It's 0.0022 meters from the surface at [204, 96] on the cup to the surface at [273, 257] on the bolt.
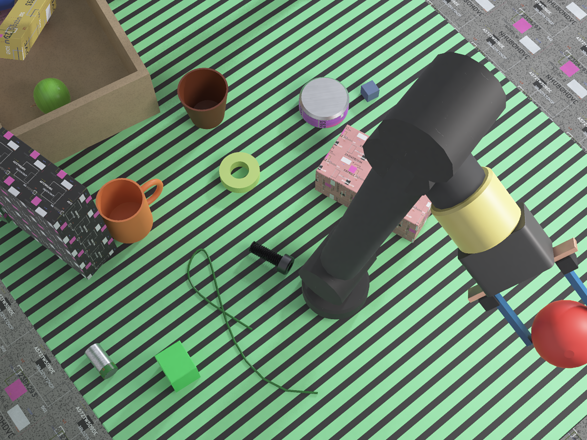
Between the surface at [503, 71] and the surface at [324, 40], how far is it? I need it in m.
about 1.16 meters
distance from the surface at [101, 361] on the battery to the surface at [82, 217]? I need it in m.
about 0.22 meters
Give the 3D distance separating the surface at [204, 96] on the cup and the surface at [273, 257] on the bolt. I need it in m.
It looks closer to 0.32 meters, so I'd double-check that 0.0022 meters.
